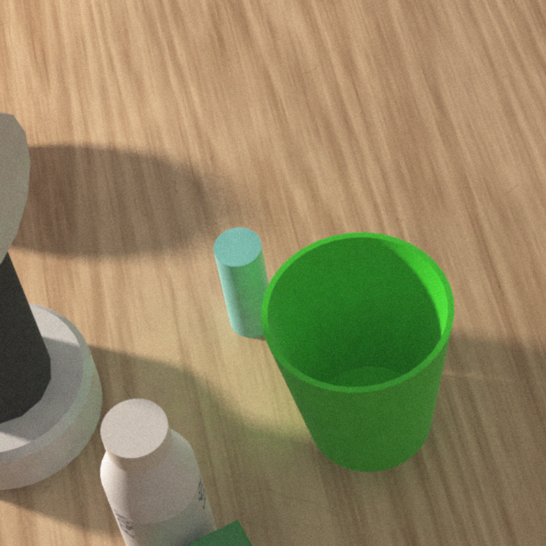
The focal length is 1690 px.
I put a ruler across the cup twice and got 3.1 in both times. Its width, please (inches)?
It's 3.1 in, as stated.
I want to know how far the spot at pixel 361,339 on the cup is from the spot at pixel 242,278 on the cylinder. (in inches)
It comes to 2.5 in.
